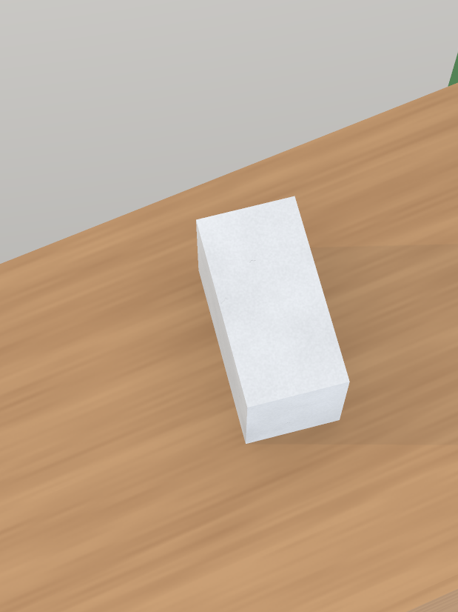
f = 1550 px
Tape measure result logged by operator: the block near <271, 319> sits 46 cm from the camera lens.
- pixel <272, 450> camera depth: 49.2 cm
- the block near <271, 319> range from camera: 46 cm
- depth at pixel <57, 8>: 136.1 cm
